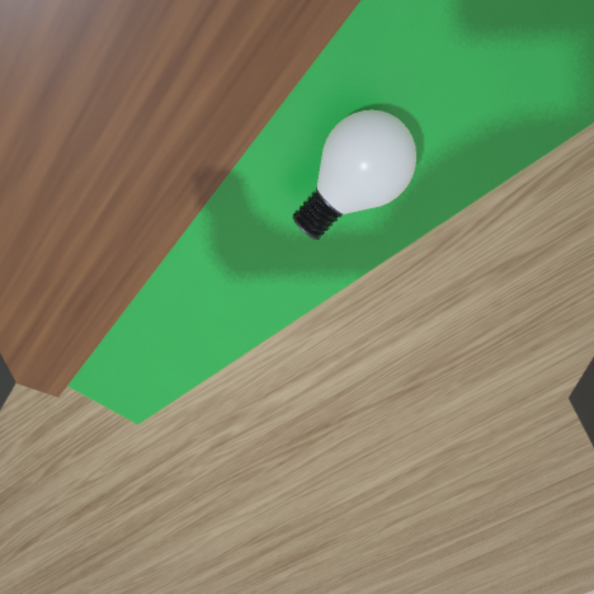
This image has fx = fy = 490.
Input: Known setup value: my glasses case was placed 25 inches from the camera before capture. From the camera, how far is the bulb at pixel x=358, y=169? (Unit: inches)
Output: around 6.1 inches
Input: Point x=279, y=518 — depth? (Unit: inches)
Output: around 80.8 inches
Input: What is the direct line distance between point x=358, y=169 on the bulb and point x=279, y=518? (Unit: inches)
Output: around 84.4 inches
